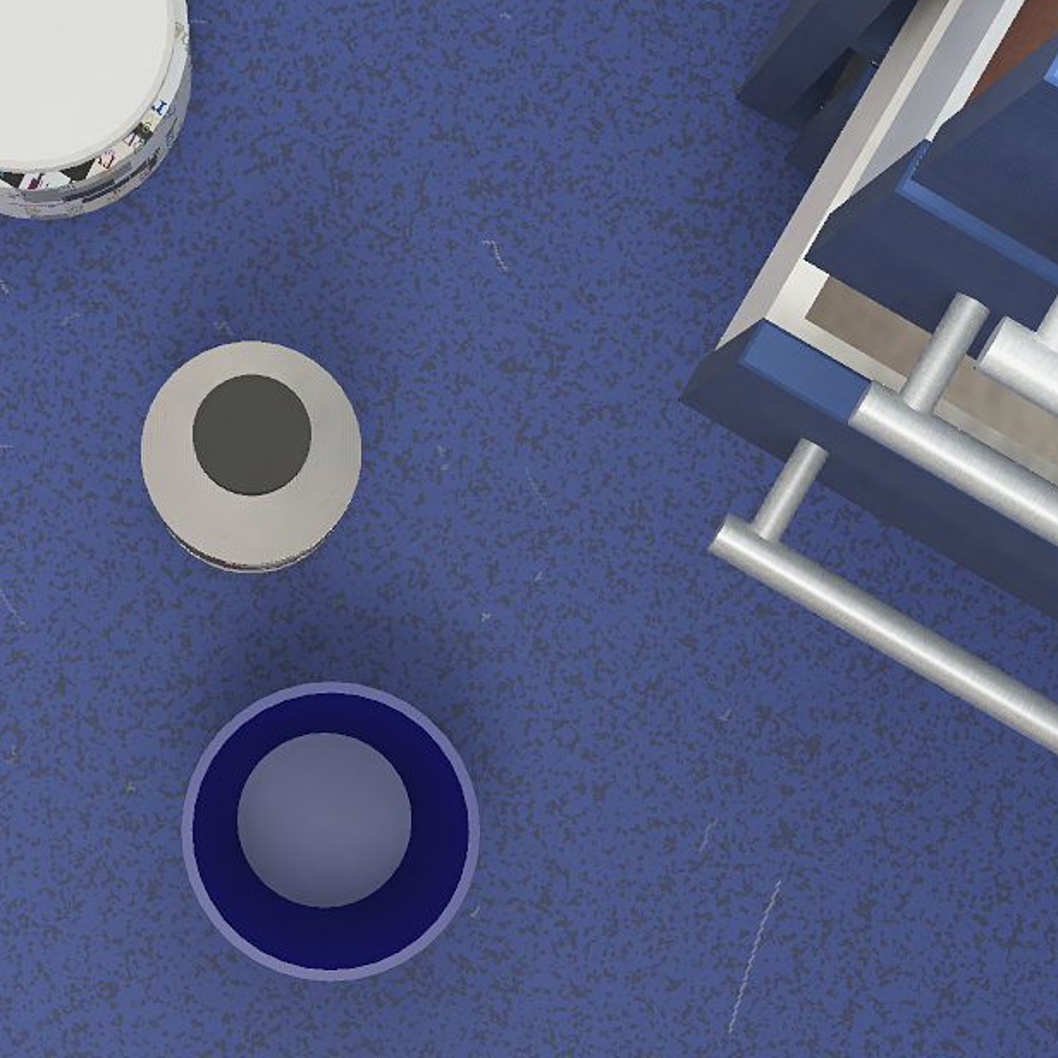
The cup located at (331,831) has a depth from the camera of 1.386 meters.
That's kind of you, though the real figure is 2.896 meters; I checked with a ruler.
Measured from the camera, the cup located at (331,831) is 2.896 meters away.
